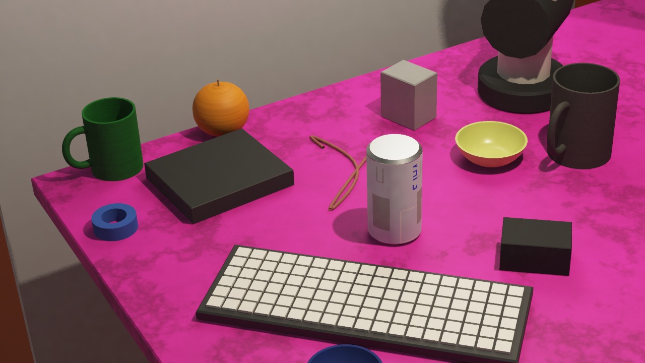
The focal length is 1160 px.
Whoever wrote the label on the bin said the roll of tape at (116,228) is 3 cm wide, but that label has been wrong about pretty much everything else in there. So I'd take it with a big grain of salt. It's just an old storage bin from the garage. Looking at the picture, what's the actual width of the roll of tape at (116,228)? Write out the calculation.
Distance from the camera ≈ 143.5 cm
Edges: (93, 225), (136, 218)
Apparent size = sqrt((136 - 93)^2 + (225 - 218)^2) = 44 px
Physical size = distance from the camera * apparent size / focal length = 143.5 * 44 / 1160 = 5.4 cm
